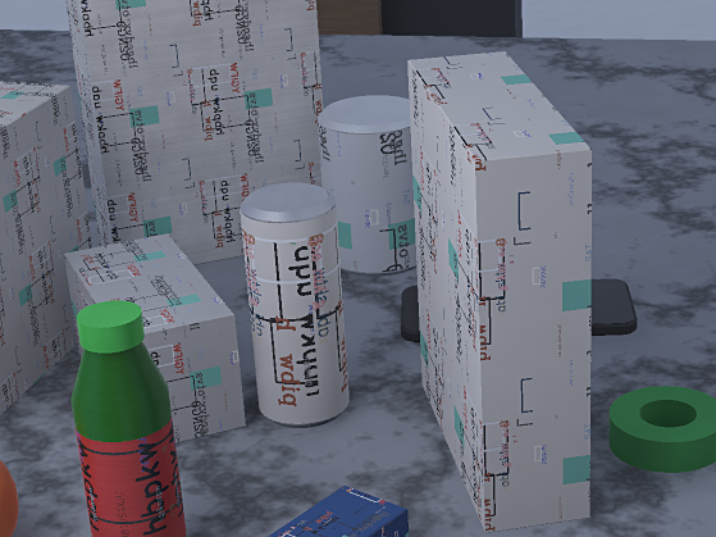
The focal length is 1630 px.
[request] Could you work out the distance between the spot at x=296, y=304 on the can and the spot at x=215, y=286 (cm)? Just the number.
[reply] 23.8
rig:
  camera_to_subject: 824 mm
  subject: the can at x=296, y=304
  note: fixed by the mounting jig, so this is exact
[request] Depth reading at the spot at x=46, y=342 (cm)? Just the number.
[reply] 93.1
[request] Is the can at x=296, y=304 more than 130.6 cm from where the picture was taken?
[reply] No.
